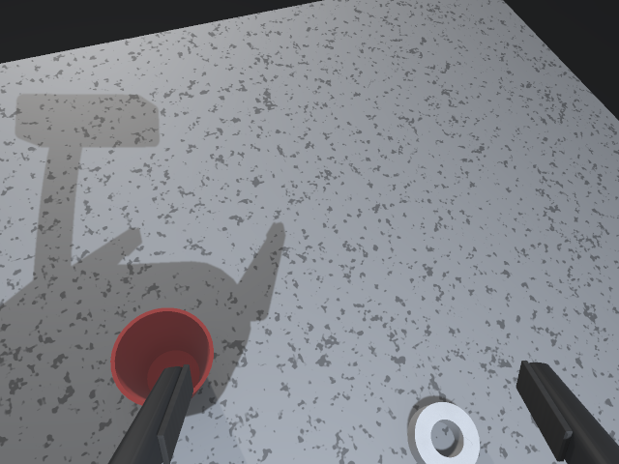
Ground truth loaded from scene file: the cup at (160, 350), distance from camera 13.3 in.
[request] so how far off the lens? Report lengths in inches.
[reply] 13.3 in.
